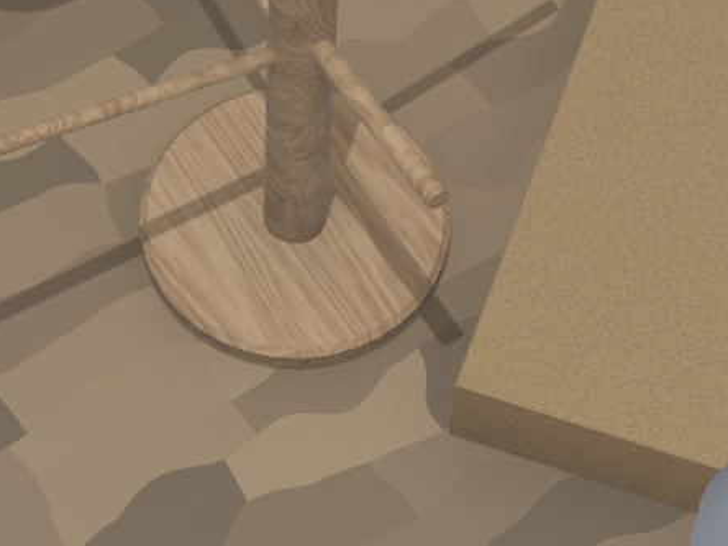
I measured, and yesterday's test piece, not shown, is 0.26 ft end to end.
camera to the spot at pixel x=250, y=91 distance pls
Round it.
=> ~5 ft.
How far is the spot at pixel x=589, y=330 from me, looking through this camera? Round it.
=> ~5 ft.
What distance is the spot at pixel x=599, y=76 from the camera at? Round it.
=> ~5 ft.
